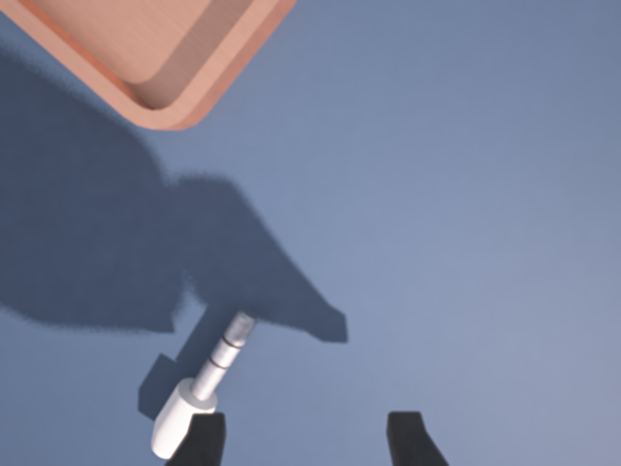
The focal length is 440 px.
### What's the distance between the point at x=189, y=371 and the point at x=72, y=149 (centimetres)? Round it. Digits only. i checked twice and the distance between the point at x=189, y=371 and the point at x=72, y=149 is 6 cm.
6

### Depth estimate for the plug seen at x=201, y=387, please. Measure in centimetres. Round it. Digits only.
10

